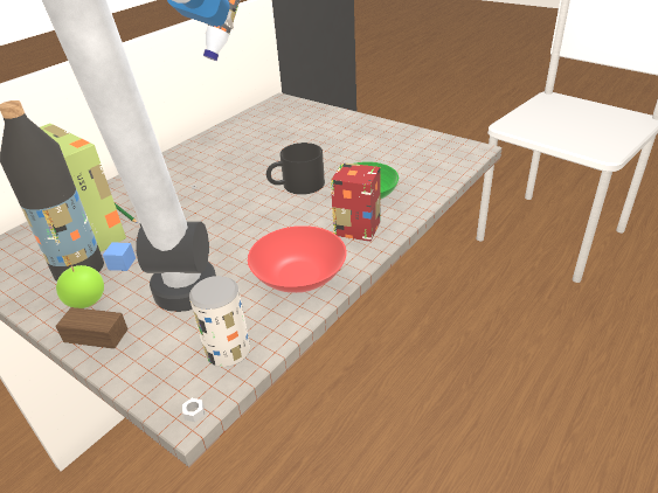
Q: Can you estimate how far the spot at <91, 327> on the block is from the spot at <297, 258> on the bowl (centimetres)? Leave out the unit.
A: 35.1
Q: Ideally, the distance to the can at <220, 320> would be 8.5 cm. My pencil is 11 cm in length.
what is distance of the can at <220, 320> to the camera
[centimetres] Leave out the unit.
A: 73.8
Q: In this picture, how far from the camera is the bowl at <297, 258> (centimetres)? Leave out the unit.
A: 98.2
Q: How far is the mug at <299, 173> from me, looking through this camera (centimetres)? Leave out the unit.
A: 113.5
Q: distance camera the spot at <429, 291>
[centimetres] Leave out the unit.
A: 190.8
